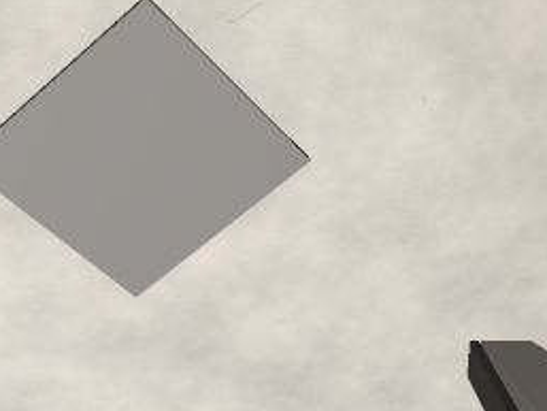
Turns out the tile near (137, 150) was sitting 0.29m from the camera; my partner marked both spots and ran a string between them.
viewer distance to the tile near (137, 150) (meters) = 0.29
